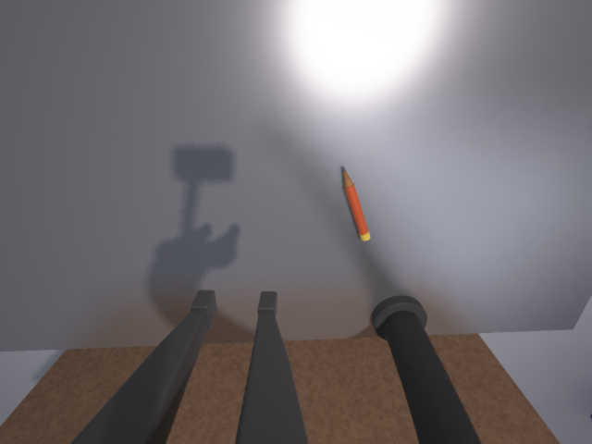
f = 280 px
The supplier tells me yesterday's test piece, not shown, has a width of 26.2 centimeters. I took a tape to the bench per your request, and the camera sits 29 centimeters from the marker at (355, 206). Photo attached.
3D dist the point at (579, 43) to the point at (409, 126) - 14.9 centimeters.
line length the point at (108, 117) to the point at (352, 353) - 56.4 centimeters.
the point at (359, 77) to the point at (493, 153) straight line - 15.5 centimeters.
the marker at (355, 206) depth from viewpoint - 29 centimeters.
